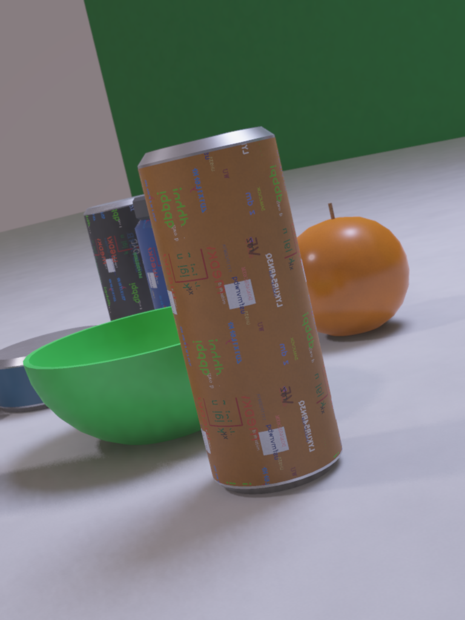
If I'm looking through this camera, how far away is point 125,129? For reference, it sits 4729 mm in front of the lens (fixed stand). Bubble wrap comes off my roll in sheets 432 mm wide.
4729 mm
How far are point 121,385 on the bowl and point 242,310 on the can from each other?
86 mm
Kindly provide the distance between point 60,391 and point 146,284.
298 mm
